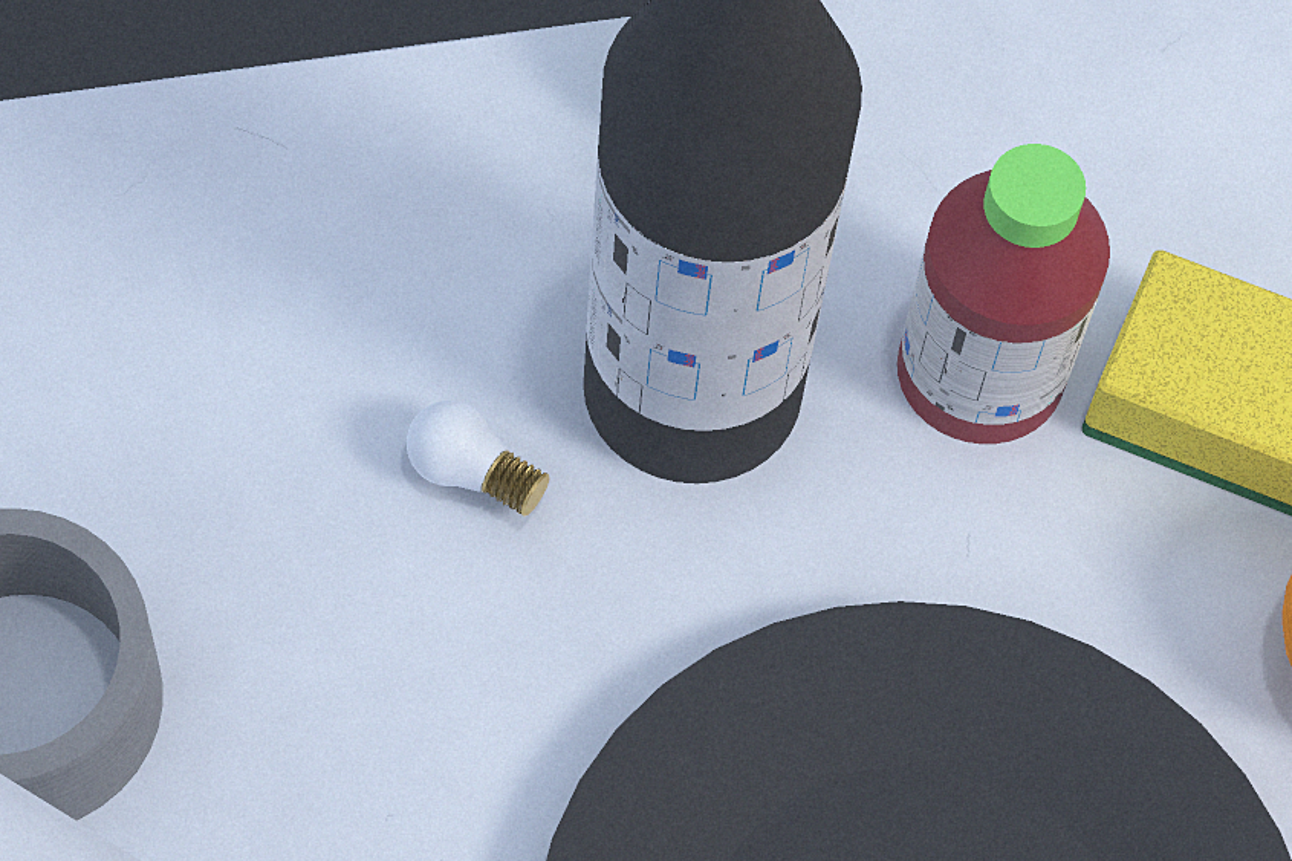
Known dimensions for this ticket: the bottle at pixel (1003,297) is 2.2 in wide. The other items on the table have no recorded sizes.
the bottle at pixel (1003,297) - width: 2.2 in.
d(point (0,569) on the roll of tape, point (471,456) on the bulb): 6.2 in.
